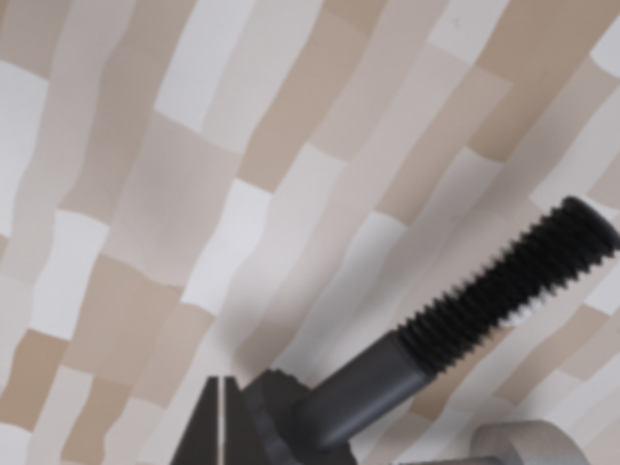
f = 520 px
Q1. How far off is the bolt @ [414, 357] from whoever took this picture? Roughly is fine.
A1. 13cm.

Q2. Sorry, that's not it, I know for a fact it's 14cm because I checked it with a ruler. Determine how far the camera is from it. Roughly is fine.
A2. 14cm.

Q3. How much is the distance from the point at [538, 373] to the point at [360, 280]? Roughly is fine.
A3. 8cm.

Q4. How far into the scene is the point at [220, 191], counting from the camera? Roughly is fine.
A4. 14cm.

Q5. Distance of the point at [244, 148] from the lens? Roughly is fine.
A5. 13cm.

